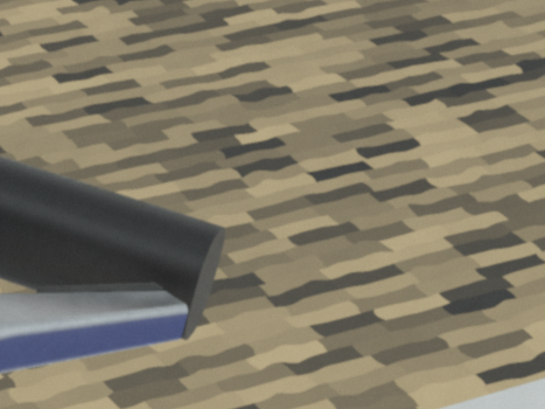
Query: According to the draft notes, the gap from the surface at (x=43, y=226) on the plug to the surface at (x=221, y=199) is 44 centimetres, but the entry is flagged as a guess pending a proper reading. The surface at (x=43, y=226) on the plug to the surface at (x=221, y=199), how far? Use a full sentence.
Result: The straight-line distance between the surface at (x=43, y=226) on the plug and the surface at (x=221, y=199) is 235.6 centimetres.
